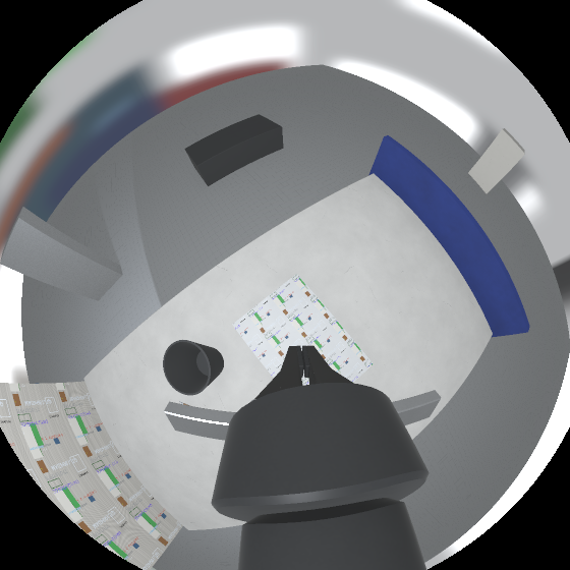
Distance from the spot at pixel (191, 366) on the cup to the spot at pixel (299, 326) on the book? roughly 20.9 centimeters
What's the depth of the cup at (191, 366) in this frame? roughly 31 centimeters
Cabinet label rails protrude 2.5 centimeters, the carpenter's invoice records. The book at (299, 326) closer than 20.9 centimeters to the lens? no
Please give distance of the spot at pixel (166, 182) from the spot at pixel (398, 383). roughly 224.5 centimeters
